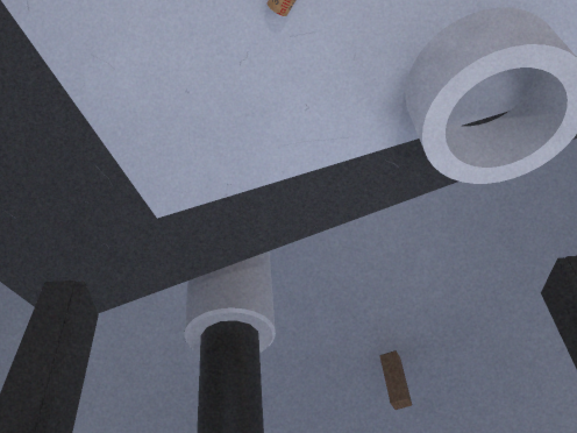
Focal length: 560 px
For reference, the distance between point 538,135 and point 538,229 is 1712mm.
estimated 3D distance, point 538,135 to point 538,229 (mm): 1712
